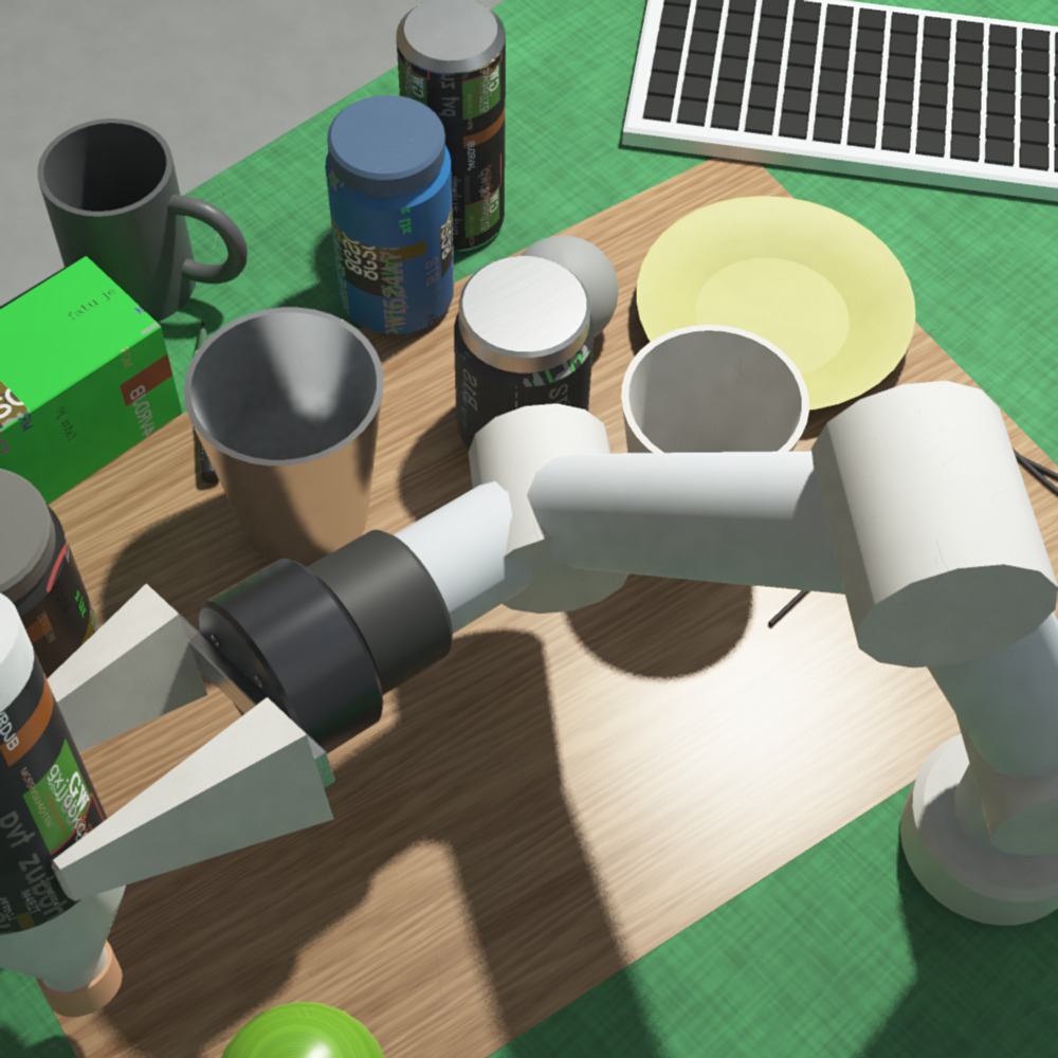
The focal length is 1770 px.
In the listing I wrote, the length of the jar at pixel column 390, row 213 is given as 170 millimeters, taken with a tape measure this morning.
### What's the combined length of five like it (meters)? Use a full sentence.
That comes to 0.85 meters.

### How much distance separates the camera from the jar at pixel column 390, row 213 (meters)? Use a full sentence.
In camera coordinates, the jar at pixel column 390, row 213 has a depth of 1.149 meters.

